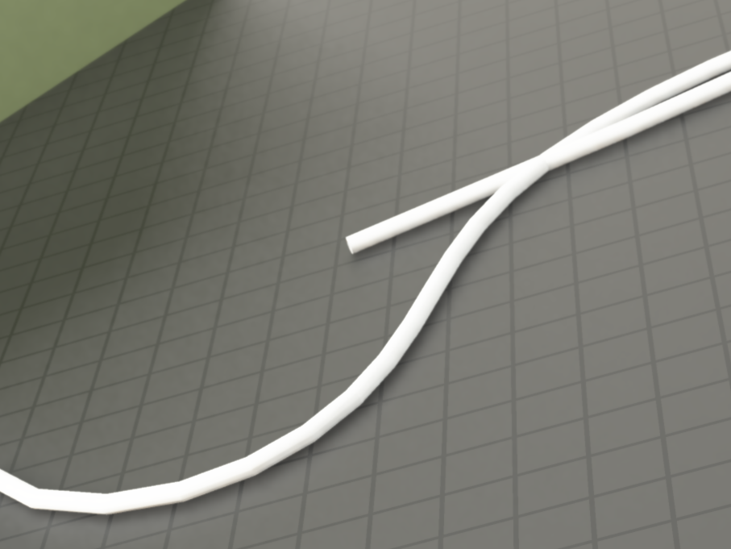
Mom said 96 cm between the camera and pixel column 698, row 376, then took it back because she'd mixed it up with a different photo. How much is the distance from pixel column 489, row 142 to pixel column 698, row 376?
14 cm
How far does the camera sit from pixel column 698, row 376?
41 cm
